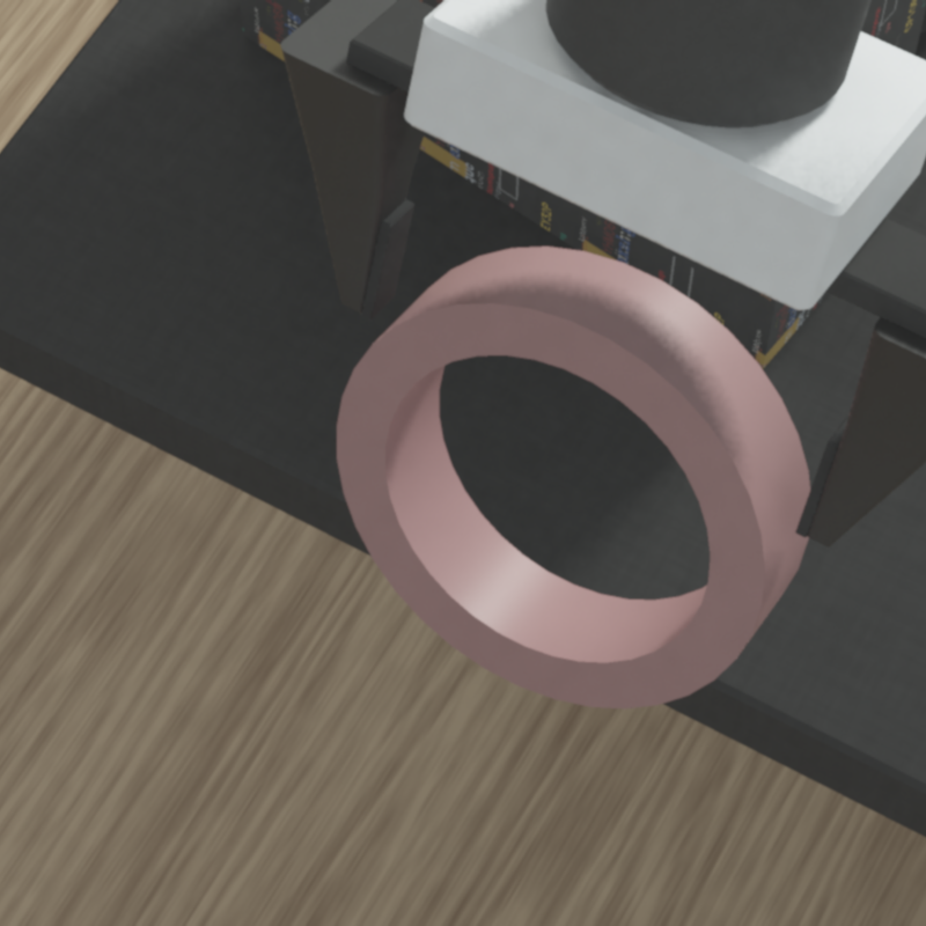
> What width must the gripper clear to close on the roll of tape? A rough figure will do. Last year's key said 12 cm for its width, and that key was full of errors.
about 10 cm
